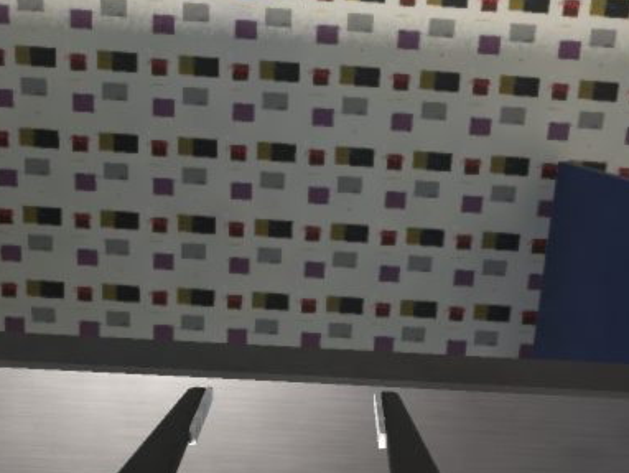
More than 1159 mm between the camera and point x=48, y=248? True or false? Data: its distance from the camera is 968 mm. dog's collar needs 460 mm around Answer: false
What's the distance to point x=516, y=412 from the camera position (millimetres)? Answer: 183 mm from the camera.
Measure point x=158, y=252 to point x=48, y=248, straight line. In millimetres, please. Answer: I get 179 mm.
